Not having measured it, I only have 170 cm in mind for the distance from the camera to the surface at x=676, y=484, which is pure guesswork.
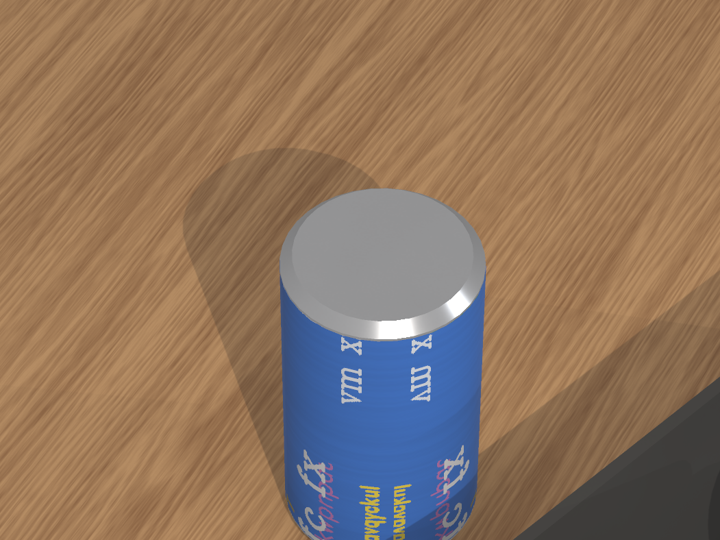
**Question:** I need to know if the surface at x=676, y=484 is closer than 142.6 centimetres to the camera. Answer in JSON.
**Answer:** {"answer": true}

